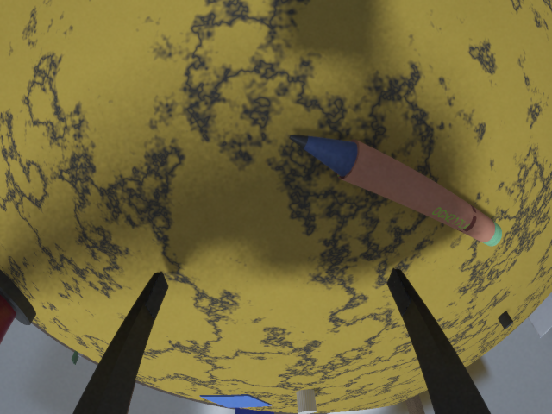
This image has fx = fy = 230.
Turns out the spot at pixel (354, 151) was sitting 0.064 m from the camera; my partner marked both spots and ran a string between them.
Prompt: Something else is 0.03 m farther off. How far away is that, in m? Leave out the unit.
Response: 0.094

